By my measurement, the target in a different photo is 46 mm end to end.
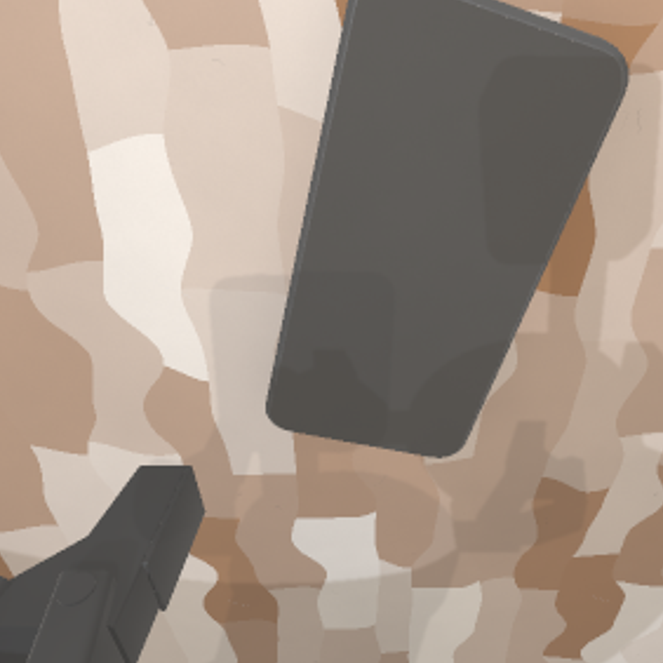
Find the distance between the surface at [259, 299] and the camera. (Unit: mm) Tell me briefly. About 196 mm.
